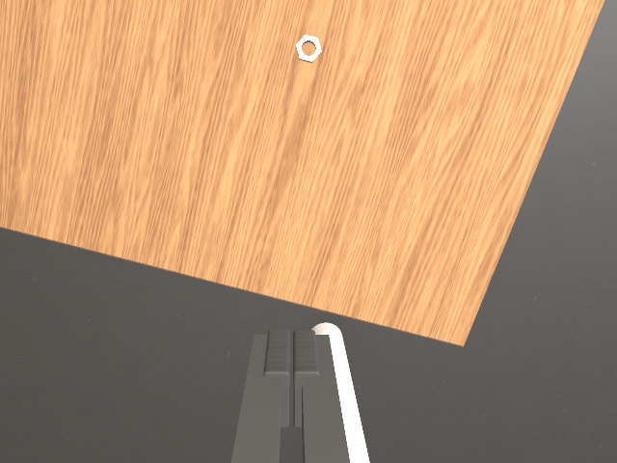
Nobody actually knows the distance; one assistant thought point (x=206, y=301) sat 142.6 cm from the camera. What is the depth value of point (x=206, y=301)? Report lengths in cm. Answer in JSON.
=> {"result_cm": 112.2}
